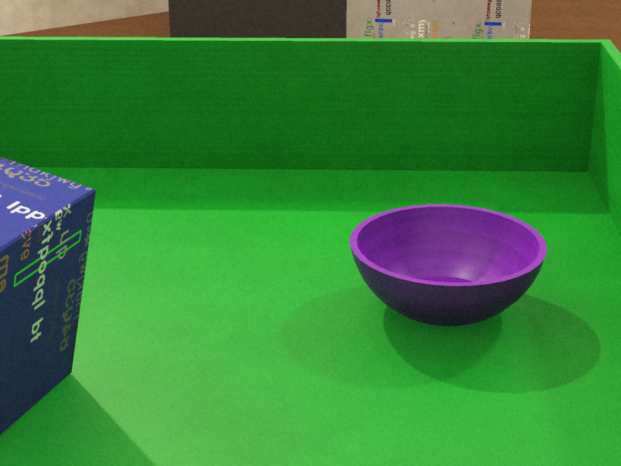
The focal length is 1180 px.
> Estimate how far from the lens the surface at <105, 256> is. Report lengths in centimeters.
54.8 cm
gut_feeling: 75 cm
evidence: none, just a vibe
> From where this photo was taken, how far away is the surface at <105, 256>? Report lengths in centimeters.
54.8 cm
